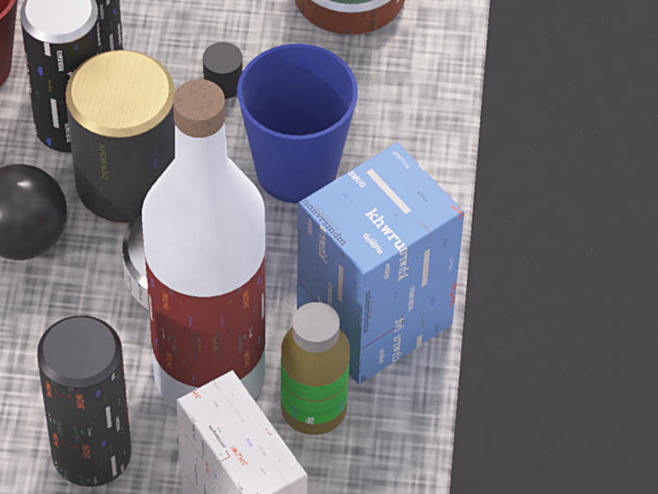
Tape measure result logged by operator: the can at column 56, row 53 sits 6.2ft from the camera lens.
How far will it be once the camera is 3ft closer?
3.2ft.
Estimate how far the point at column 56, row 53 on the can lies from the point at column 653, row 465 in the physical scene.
4.2ft.
